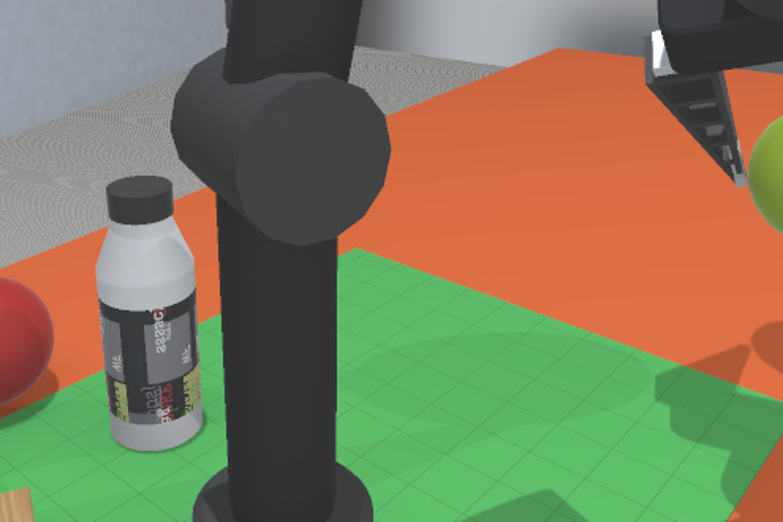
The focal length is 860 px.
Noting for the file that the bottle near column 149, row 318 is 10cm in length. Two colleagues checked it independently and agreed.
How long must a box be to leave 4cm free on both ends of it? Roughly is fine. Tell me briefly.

It works out to 18cm.

